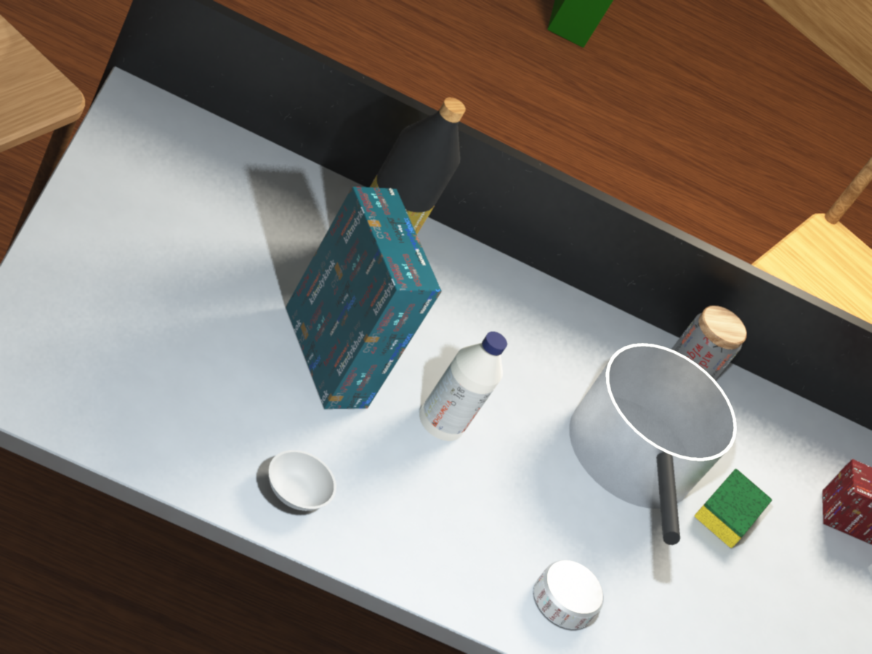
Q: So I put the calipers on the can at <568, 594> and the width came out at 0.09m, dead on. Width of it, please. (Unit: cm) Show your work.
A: Actual size ≈ 9.0 cm, as given
So the width is 9.0 cm.
